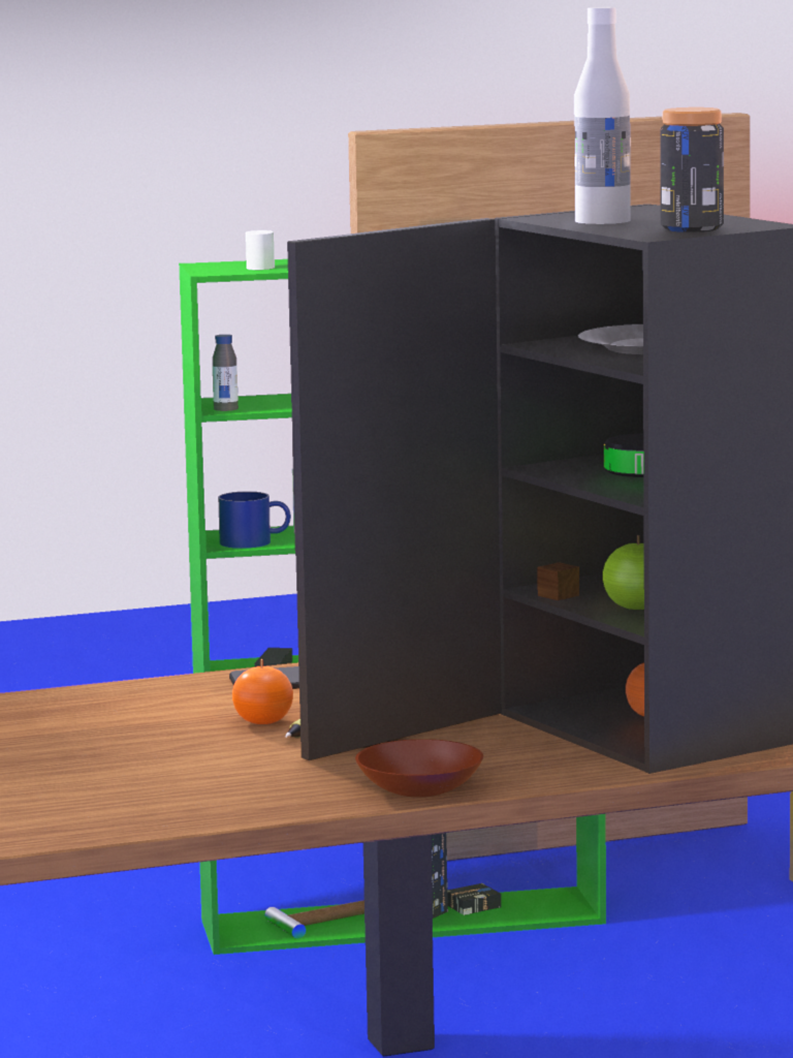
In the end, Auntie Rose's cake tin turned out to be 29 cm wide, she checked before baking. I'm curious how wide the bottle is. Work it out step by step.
Depth ≈ 338.8 cm
Edge pixels: (575, 115), (629, 115)
Size in the image = 629 − 575 = 54 px
Focal length ≈ 3120 px
Actual size = depth × size in the image ÷ focal length = 338.8 × 54 ÷ 3120 = 5.9 cm
